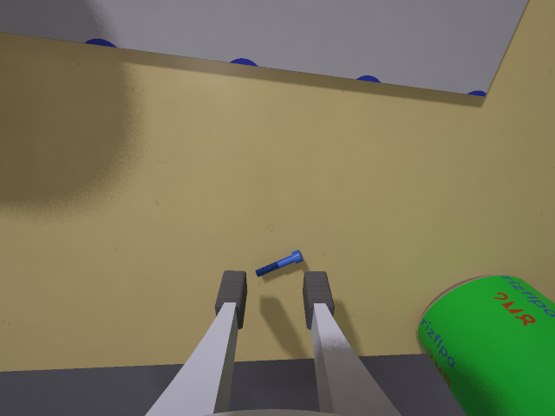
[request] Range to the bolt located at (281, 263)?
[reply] About 12.6 cm.
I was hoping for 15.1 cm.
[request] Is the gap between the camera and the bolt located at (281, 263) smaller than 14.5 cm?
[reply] Yes.
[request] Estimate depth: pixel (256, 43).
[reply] About 8.4 cm.
